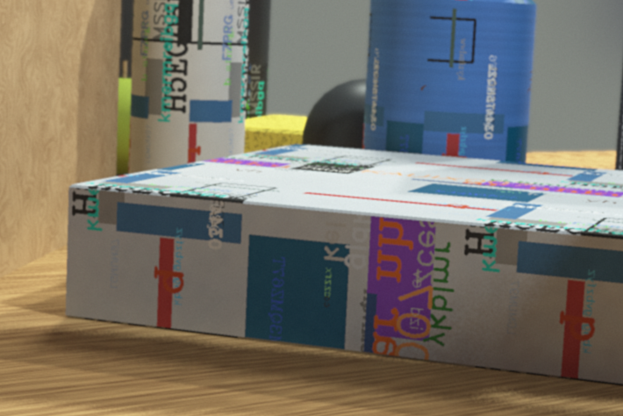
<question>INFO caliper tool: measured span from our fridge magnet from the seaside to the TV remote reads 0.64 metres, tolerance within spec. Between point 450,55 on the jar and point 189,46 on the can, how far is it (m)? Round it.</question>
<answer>0.12 metres</answer>
